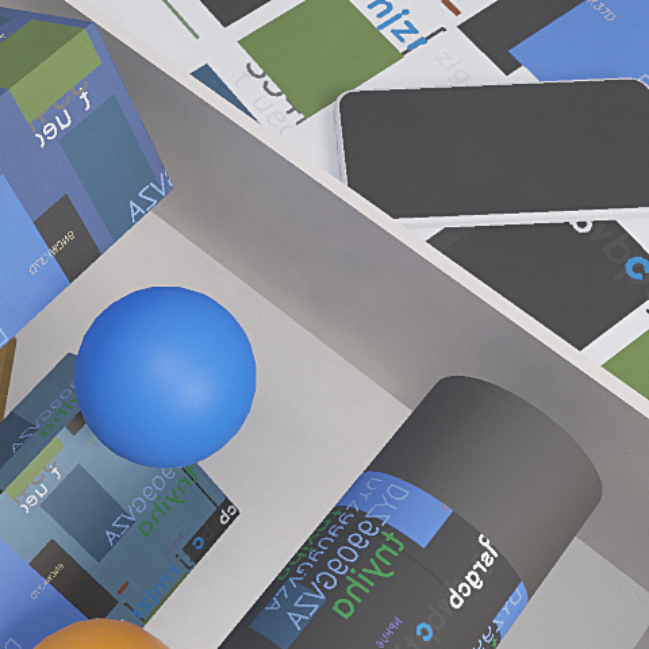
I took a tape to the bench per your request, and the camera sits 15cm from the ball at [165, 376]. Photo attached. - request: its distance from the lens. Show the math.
Distance from the camera = 15.0 cm (your figure)
So the depth is 15.0 cm.
